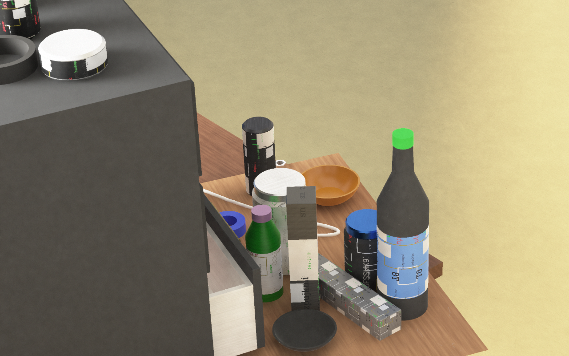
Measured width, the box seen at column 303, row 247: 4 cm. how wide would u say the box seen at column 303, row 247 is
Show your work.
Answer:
True size ≈ 4.0 cm (from the question)
No estimate is needed, so the answer is 4.0 cm.
